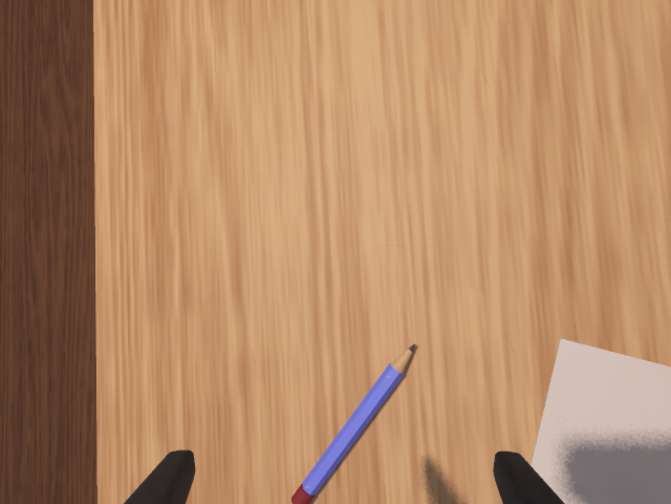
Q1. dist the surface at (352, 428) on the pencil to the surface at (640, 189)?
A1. Around 0.2 meters.

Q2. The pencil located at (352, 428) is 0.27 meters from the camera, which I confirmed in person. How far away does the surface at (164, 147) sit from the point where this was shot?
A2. Around 0.33 meters.

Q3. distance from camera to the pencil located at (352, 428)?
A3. 0.27 meters.

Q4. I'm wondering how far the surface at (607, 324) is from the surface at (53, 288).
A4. Around 1.15 meters.

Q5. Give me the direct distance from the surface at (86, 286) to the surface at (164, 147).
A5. Around 0.88 meters.

